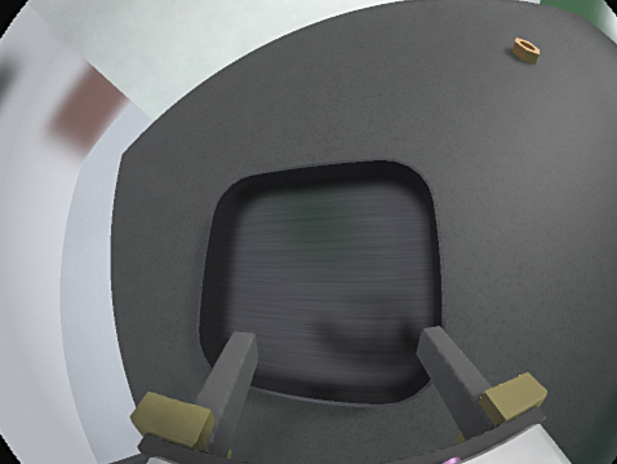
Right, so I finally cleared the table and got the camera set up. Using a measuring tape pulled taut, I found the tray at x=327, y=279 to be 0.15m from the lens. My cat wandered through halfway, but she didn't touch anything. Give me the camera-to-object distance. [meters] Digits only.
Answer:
0.15
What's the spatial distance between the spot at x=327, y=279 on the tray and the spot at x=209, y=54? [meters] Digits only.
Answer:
0.649
